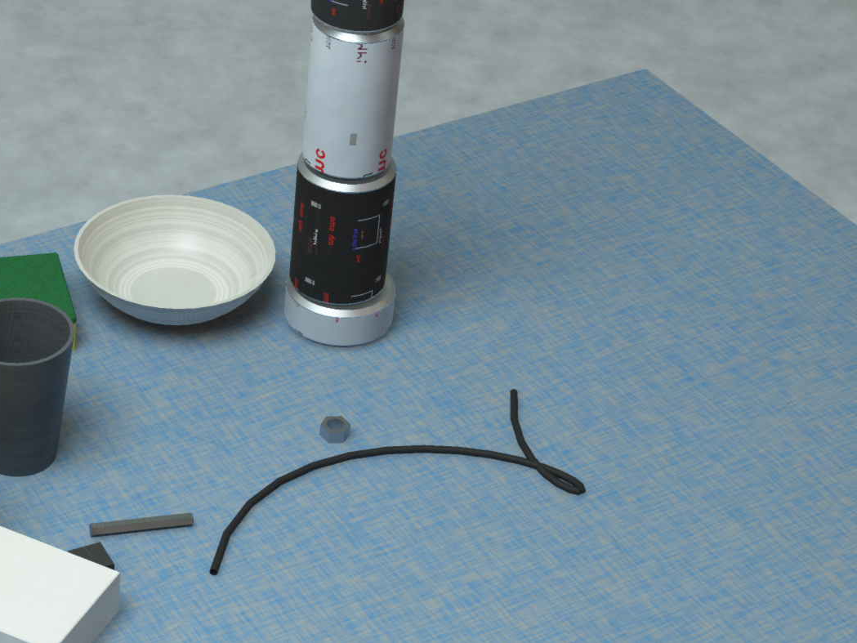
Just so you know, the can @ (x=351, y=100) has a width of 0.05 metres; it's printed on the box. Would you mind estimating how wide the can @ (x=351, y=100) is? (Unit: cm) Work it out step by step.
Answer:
Actual span ≈ 5.0 cm (from the question)
So the width is 5.0 cm.
